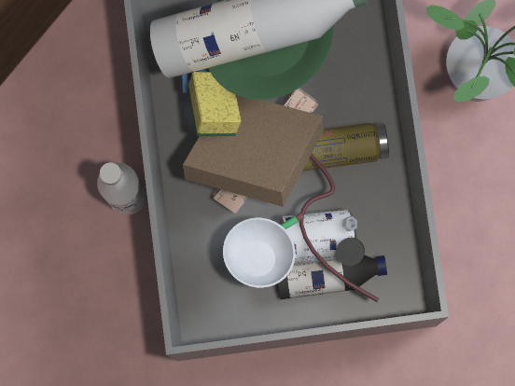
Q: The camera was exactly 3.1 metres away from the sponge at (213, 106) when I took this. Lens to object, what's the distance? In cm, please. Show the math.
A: Depth = 310.0 cm (given)
No estimate is needed, so the answer is 310.0 cm.
